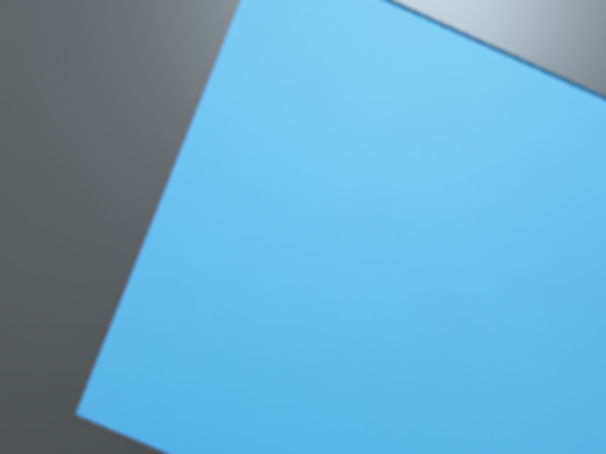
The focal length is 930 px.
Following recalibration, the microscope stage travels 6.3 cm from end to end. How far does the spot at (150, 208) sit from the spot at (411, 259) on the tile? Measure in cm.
5.2 cm
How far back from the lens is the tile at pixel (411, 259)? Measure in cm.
17 cm
